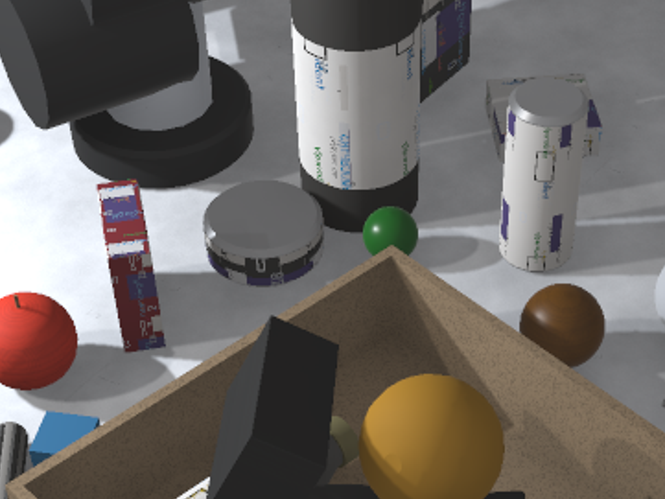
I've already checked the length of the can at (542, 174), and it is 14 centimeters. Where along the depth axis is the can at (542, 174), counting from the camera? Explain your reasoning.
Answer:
True size ~ 14.0 cm (from the question)
Edge pixels: (531, 271), (551, 77)
Apparent size = sqrt((551 - 531)**2 + (271 - 77)**2) = 195 px
Focal length ~ 1510 px
Depth = focal length * true size / apparent size = 1510 * 14.0 / 195 = 108.4 cm
